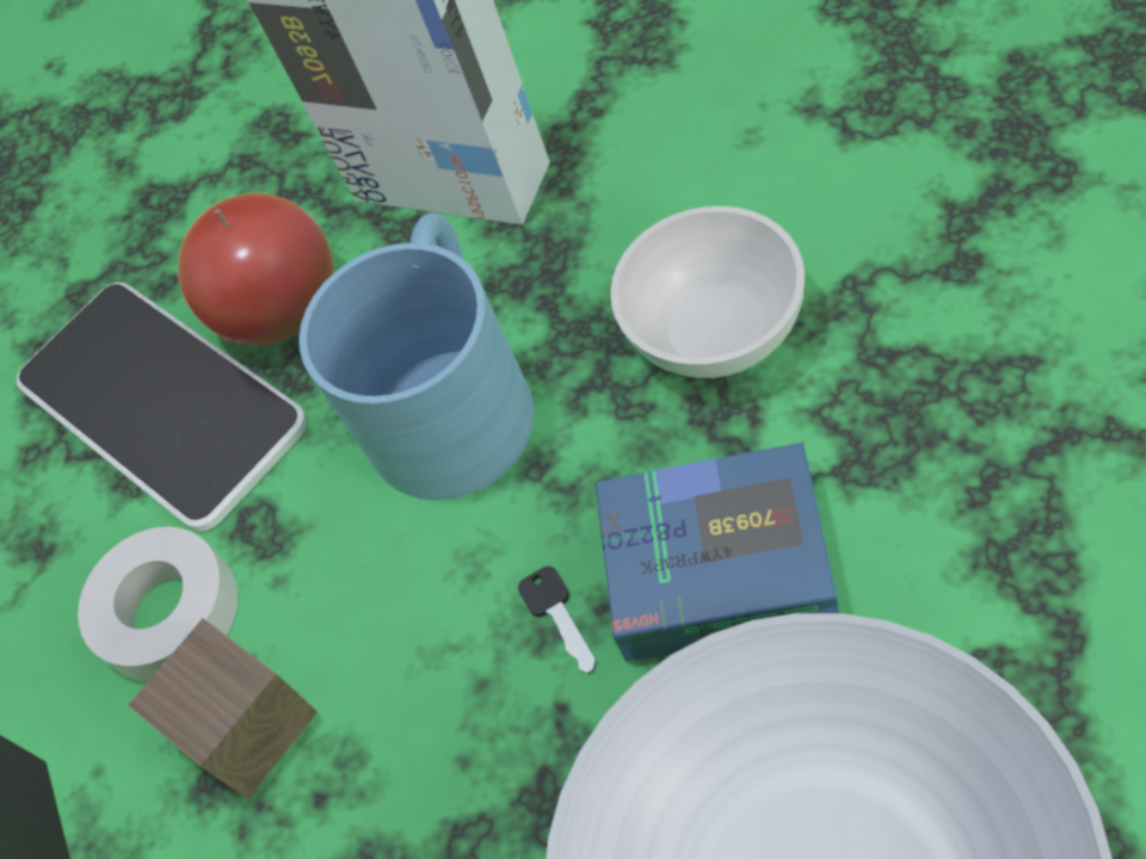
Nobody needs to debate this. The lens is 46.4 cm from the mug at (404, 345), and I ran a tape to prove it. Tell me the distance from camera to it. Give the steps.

Distance from the camera ~ 46.4 cm (as stated)
No estimate is needed, so the answer is 46.4 cm.
